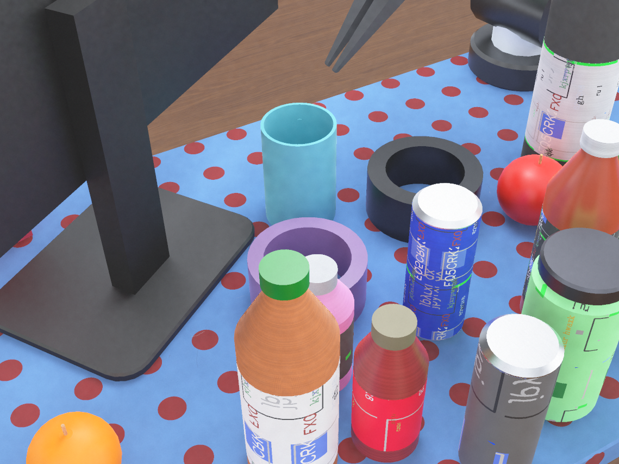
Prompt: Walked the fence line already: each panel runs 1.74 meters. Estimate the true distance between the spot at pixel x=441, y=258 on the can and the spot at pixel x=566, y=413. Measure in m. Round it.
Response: 0.15

